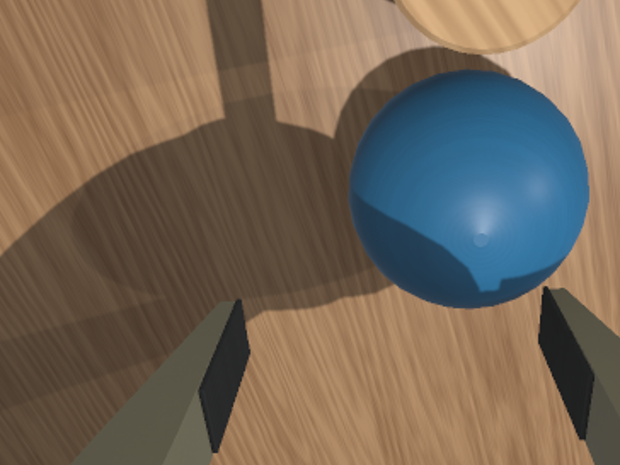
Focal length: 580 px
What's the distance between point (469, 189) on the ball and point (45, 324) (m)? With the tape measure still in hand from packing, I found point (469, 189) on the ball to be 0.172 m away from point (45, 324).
0.172 m
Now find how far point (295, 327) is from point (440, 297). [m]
0.085 m
